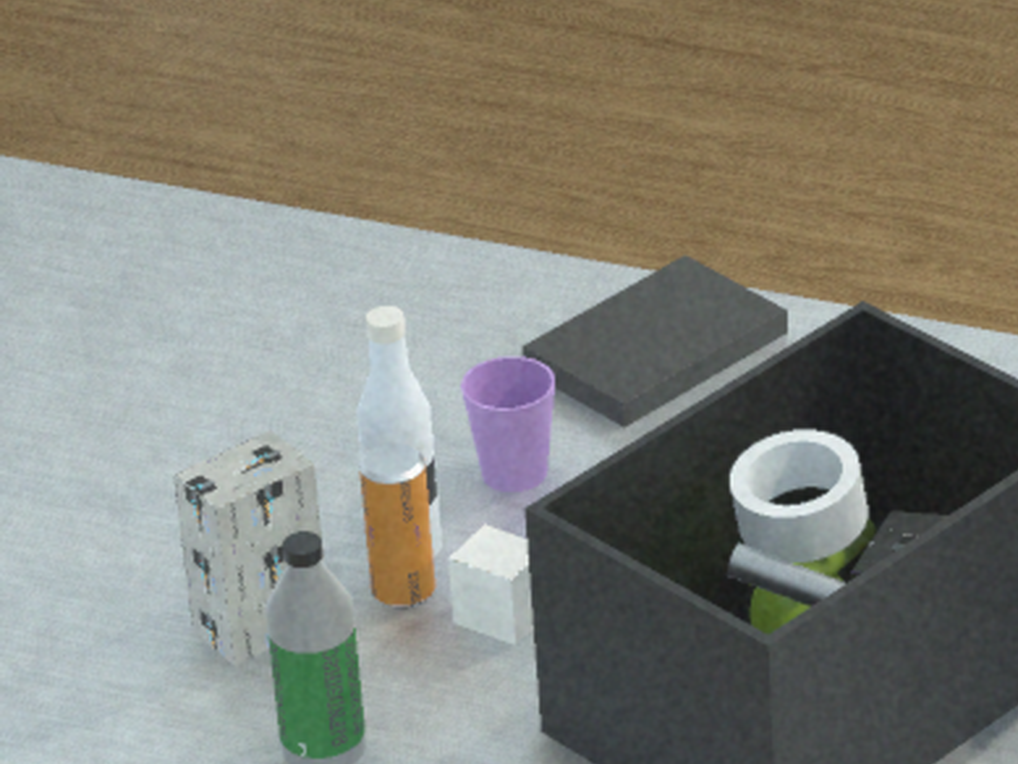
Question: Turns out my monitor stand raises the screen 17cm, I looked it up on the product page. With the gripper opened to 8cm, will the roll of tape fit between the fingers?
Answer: no

